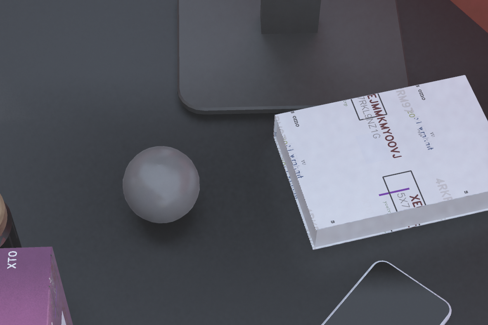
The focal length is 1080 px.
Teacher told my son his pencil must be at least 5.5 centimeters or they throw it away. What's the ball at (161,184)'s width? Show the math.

Depth ≈ 92.2 cm
Endpoints: (134, 211), (188, 157)
Span in pixels = √((188 − 134)² + (211 − 157)²) = 76 px
Physical span = depth × span in pixels ÷ focal length = 92.2 × 76 ÷ 1080 = 6.5 cm
